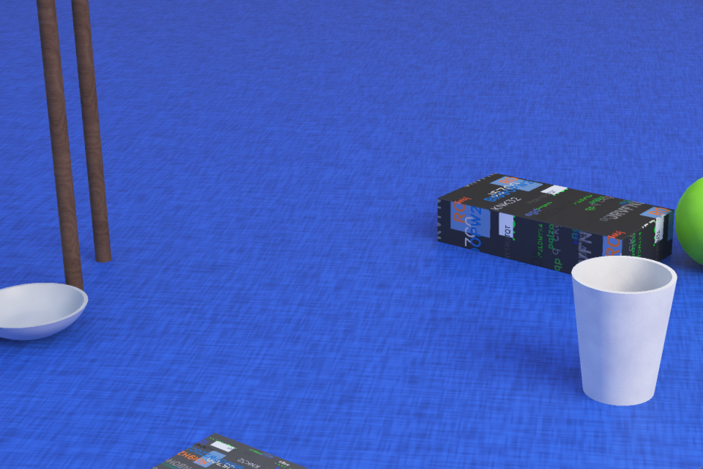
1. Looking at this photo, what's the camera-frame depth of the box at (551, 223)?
109.4 centimeters
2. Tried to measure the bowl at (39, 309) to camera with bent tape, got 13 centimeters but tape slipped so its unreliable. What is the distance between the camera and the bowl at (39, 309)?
104.1 centimeters
